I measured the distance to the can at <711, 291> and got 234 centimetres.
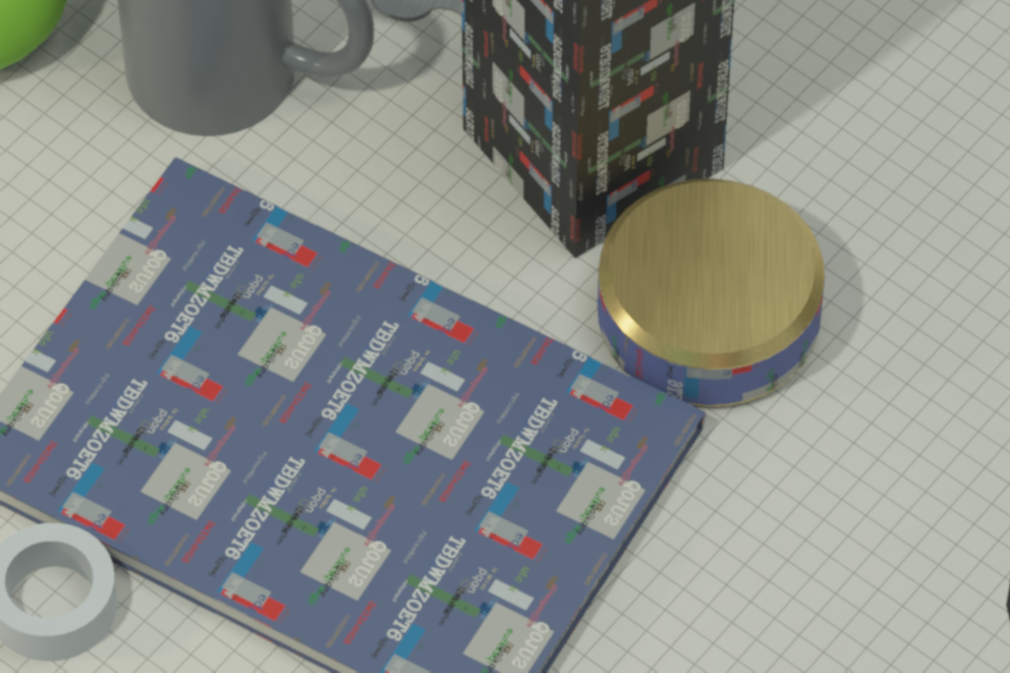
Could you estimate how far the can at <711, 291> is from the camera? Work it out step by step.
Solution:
Depth ≈ 234.0 cm (from the question)
No estimate is needed, so the answer is 234.0 cm.
